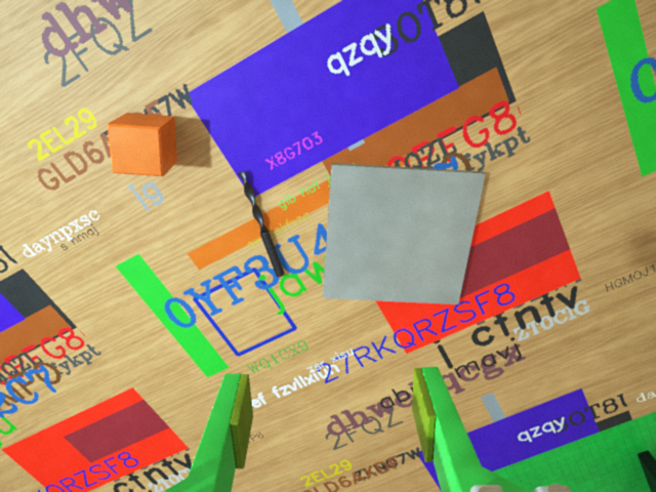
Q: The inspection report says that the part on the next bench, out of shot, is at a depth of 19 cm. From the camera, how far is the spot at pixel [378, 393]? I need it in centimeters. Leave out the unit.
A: 44
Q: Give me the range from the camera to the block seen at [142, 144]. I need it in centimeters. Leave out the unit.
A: 30.4
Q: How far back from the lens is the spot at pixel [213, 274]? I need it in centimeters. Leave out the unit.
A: 38.5
